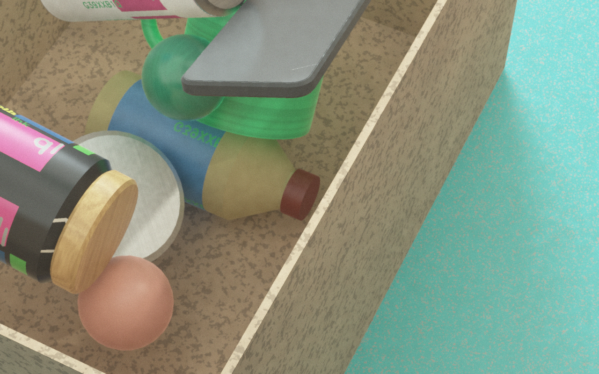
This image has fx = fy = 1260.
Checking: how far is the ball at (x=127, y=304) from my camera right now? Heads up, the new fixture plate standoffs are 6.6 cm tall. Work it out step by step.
Actual size: about 5.2 cm
Endpoints: (95, 339), (160, 270)
Apparent size = sqrt((160 - 95)^2 + (339 - 270)^2) = 95 px
Depth = focal length * actual size / apparent size = 1260 * 5.2 / 95 = 69.0 cm
